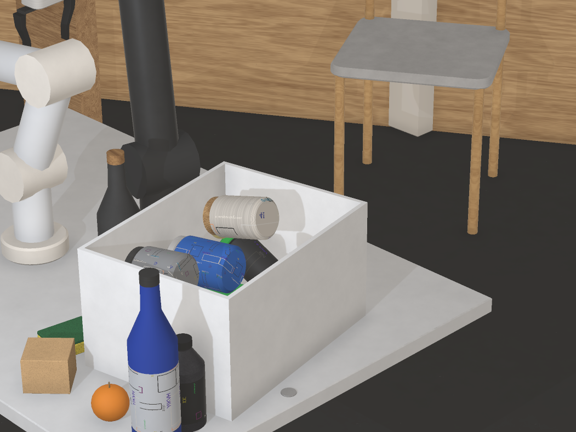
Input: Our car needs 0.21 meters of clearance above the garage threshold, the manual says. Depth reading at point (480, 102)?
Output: about 4.48 meters
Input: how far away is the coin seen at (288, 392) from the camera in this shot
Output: about 2.72 meters
